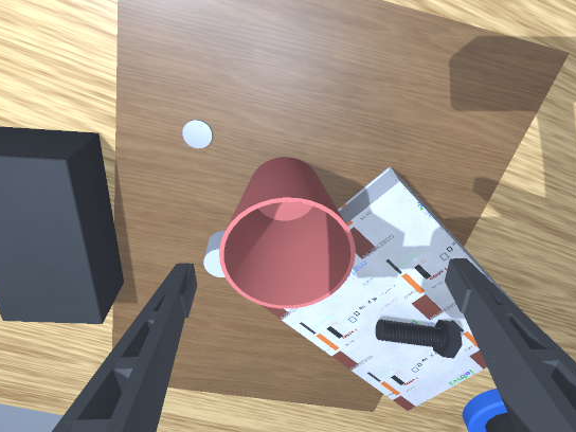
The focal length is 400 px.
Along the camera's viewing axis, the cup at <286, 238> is 342 millimeters out.
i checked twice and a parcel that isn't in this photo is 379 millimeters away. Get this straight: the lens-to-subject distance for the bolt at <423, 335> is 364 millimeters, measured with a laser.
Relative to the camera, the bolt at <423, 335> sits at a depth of 364 millimeters.
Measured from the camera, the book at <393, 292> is 364 millimeters away.
